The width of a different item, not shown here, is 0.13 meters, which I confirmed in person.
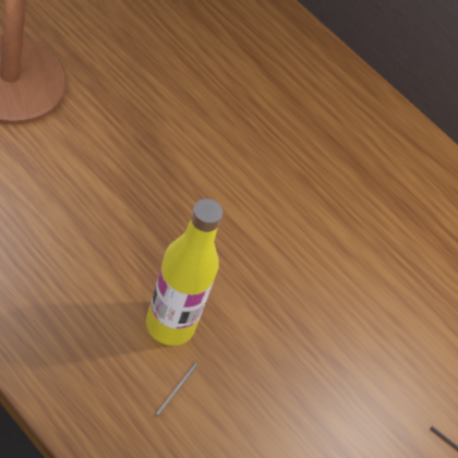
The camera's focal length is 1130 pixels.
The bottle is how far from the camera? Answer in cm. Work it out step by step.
Physical size ≈ 5.7 cm
Opposite edges: (163, 263), (213, 280)
Apparent size = √((213 − 163)² + (280 − 263)²) = 53 px
Distance from the camera = focal length × physical size / apparent size = 1130 × 5.7 / 53 = 121.5 cm
